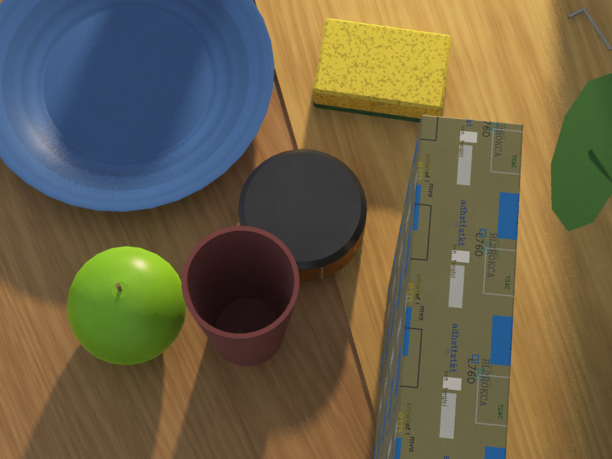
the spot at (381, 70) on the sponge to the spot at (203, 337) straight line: 9 inches
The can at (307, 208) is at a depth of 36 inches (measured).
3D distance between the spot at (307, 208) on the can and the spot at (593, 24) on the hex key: 10 inches
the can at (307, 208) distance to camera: 36 inches
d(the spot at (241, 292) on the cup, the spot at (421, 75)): 8 inches
